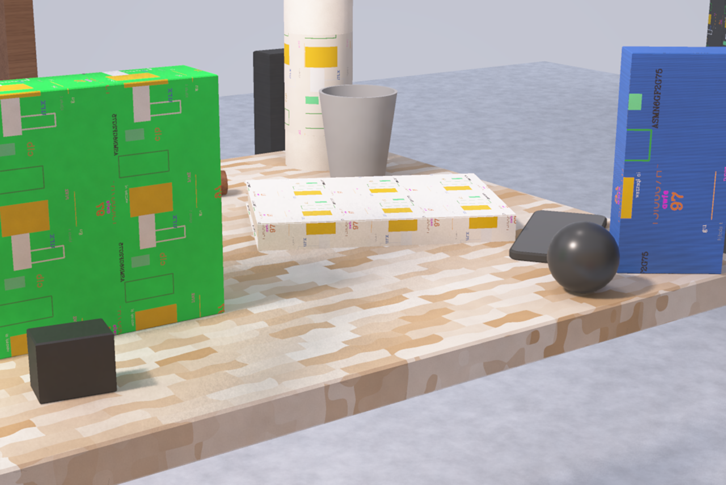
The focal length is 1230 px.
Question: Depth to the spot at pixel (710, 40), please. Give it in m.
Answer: 6.125 m

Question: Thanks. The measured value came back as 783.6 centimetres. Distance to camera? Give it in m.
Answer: 7.836 m

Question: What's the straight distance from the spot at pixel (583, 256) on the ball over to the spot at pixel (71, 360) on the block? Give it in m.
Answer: 0.51 m

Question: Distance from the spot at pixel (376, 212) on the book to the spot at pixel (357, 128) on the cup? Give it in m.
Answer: 0.247 m

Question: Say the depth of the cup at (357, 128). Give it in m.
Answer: 1.643 m

